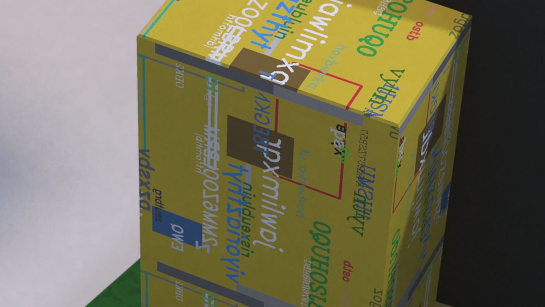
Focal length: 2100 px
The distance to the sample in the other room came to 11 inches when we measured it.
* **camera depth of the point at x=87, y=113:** 81 inches.
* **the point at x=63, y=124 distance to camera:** 80 inches.
